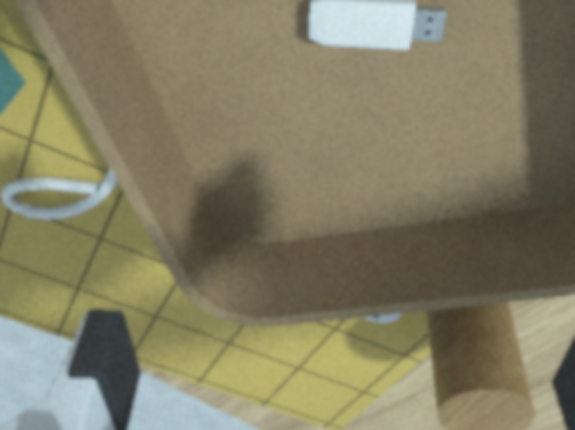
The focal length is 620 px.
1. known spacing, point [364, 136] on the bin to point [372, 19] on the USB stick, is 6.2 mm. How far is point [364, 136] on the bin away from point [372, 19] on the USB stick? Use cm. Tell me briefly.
That 6.2 mm doesn't fit this picture. I'd estimate 6.2 cm.
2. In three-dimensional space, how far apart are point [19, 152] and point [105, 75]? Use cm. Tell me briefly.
roughly 10 cm
